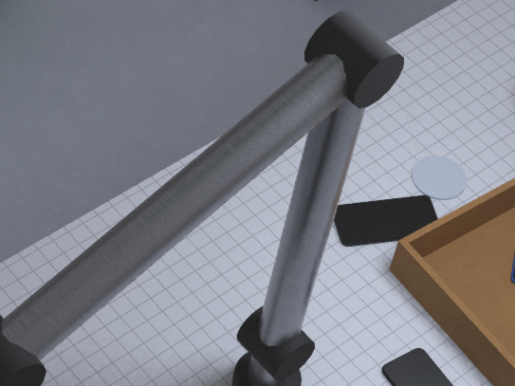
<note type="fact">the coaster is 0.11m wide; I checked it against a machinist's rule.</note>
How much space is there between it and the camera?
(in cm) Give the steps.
Real size ≈ 11.0 cm (given)
Edge pixels: (412, 177), (466, 177)
Size in pixels = 466 − 412 = 54 px
Focal length ≈ 1550 px
Depth = focal length × real size ÷ size in pixels = 1550 × 11.0 ÷ 54 = 315.7 cm
